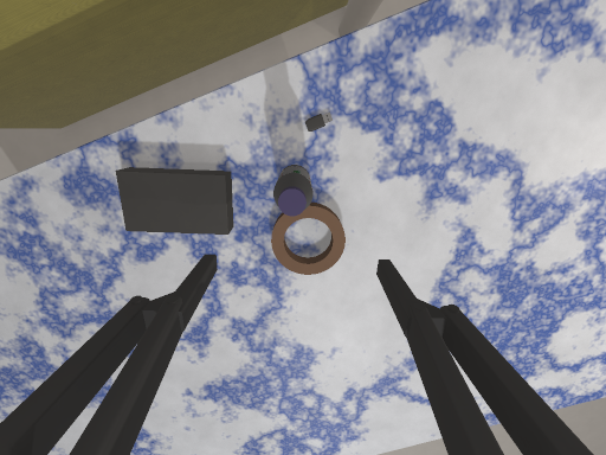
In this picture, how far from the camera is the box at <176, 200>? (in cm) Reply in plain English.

It's 40.3 cm away.

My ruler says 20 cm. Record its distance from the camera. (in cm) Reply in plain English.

It's 20 cm away.

